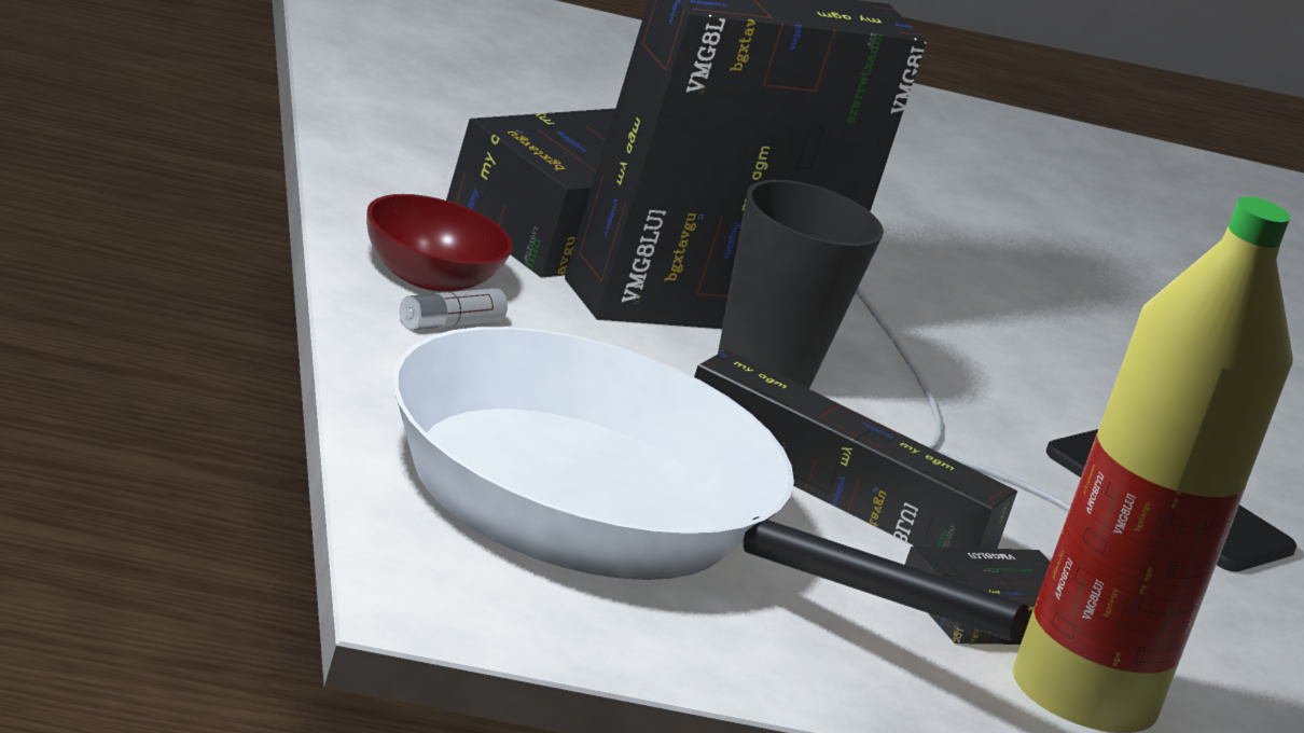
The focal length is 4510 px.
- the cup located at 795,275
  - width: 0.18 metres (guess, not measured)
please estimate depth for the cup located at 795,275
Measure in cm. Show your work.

True size: about 7.7 cm
Edge pixels: (735, 256), (851, 301)
Apparent size = sqrt((851 - 735)^2 + (301 - 256)^2) = 124 px
Distance = focal length * true size / apparent size = 4510 * 7.7 / 124 = 280.1 cm
